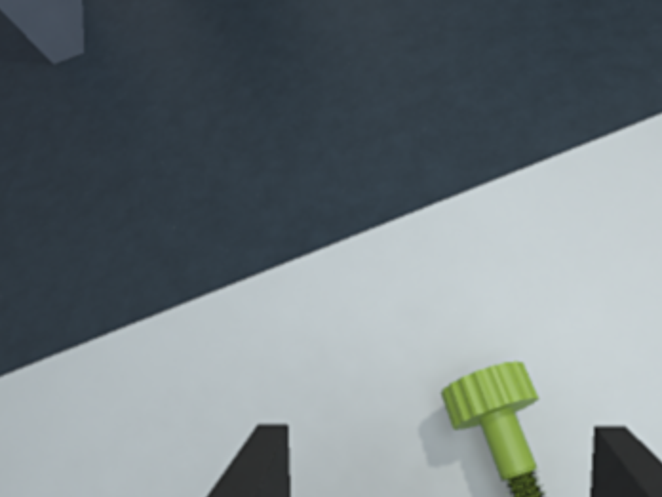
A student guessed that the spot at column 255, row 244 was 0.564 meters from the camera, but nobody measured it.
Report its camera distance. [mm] 1464 mm.
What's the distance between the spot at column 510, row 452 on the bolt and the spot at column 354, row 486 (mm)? 93 mm.
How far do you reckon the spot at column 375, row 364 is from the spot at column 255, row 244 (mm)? 1190 mm.
